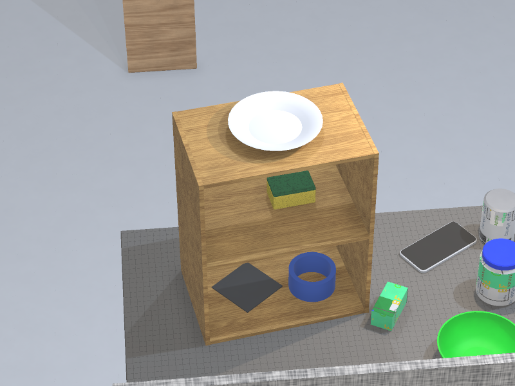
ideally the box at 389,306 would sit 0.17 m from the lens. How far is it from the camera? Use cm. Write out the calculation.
Actual size ≈ 5.4 cm
Edge pixels: (377, 299), (401, 312)
Size in the image = √((401 − 377)² + (312 − 299)²) = 27 px
Focal length ≈ 1470 px
Distance = focal length × actual size ÷ size in the image = 1470 × 5.4 ÷ 27 = 294.0 cm
